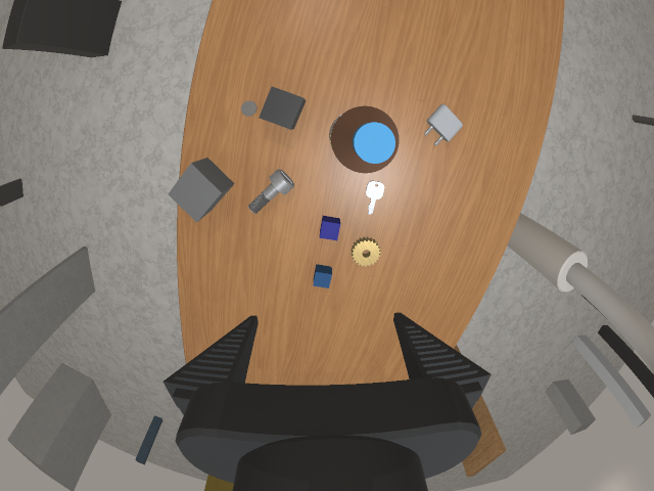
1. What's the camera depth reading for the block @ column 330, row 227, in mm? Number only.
359
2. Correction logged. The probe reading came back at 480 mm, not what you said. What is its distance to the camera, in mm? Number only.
480
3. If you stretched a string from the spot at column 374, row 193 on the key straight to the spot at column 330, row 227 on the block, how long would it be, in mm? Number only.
97
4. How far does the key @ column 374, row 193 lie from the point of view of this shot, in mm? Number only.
484
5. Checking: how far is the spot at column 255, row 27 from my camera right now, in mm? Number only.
367
